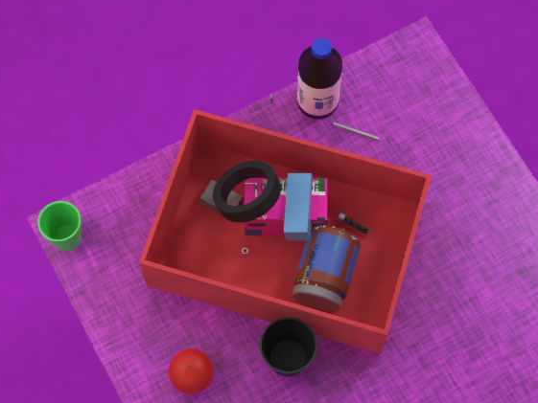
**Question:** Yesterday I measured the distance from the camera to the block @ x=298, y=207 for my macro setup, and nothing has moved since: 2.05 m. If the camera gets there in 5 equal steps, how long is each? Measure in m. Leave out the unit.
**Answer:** 0.41

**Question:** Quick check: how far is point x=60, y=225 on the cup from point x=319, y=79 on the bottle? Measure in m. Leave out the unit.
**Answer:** 0.49

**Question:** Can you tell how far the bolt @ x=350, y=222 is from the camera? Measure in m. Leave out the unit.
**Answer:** 2.13

